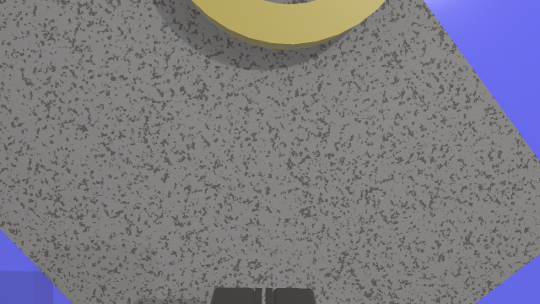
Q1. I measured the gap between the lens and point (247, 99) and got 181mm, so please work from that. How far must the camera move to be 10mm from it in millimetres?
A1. 171mm

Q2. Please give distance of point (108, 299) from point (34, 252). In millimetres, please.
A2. 38mm

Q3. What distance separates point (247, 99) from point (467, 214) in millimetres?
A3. 112mm

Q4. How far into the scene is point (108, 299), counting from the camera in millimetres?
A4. 191mm

